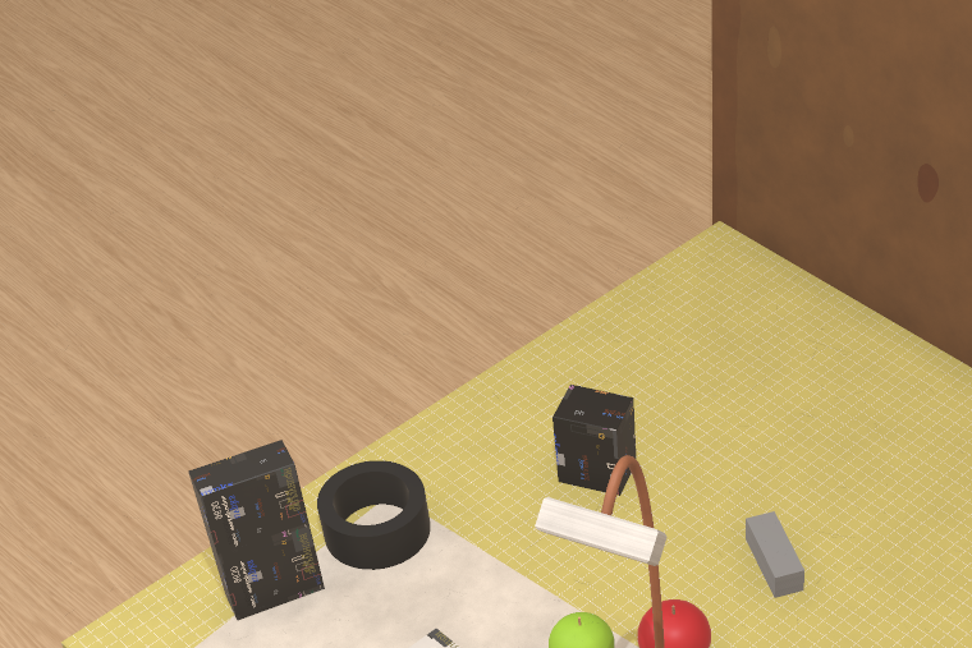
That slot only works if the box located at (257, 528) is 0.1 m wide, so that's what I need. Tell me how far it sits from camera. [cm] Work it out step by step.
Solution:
Real size ≈ 9.1 cm
Opposite edges: (211, 544), (305, 516)
Size in the image = √((305 − 211)² + (544 − 516)²) = 98 px
Focal length ≈ 1830 px
Depth = focal length × real size ÷ size in the image = 1830 × 9.1 ÷ 98 = 169.9 cm
